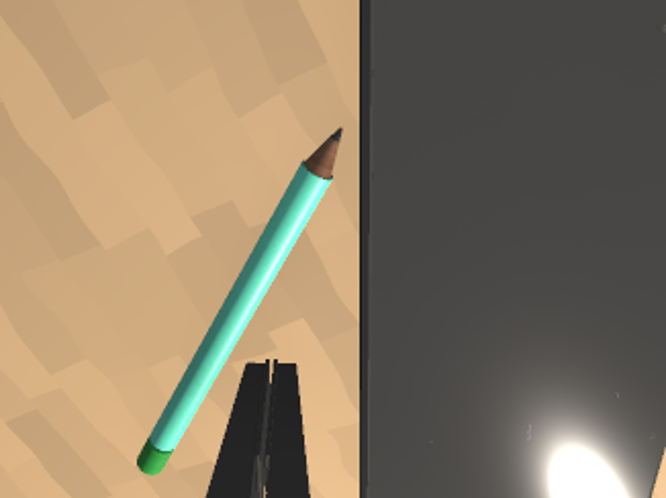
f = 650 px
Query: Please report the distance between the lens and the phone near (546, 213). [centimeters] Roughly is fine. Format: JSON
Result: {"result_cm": 13}
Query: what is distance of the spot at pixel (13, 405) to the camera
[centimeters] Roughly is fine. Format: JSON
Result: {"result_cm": 16}
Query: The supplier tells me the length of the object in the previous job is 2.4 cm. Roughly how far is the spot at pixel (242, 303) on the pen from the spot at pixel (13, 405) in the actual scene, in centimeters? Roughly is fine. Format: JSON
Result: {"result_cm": 7}
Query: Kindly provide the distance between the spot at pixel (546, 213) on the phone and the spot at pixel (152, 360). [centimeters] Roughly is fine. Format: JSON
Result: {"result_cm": 10}
